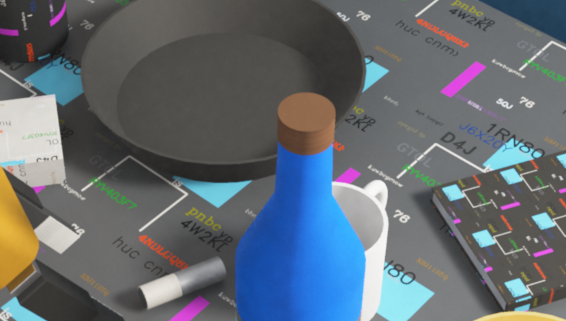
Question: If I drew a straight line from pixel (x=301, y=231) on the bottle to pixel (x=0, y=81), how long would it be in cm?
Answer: 51.4 cm

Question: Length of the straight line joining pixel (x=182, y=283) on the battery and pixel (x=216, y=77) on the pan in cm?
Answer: 24.6 cm

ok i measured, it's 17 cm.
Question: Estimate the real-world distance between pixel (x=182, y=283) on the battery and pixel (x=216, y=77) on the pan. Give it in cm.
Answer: 17 cm

